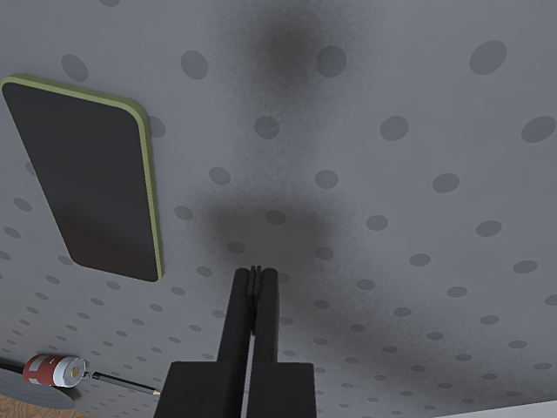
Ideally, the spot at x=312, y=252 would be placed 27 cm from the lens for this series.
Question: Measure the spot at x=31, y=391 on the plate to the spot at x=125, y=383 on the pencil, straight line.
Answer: roughly 23.6 cm

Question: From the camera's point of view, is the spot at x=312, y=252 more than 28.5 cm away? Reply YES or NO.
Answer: NO

